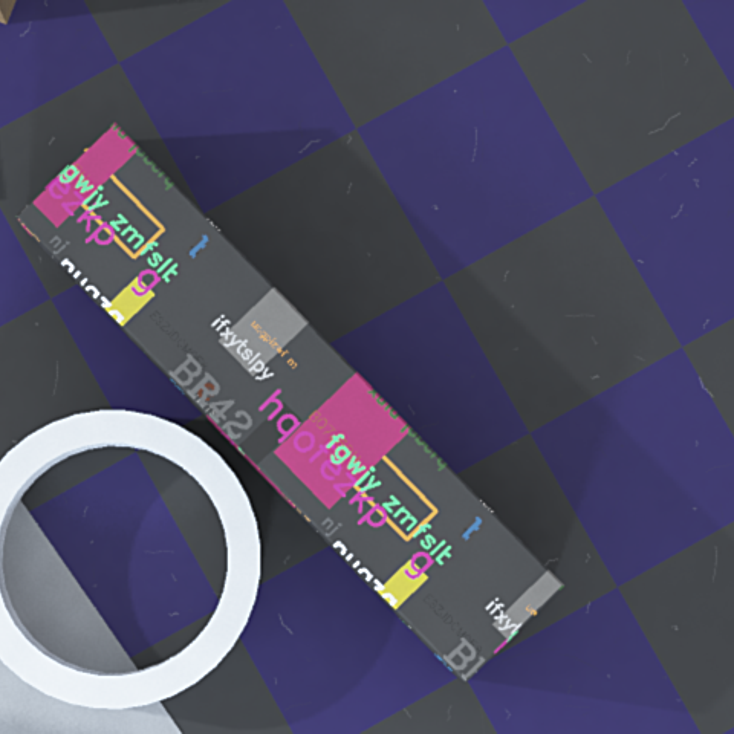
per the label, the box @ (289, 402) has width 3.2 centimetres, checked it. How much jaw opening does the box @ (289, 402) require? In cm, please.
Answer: 3.2 cm
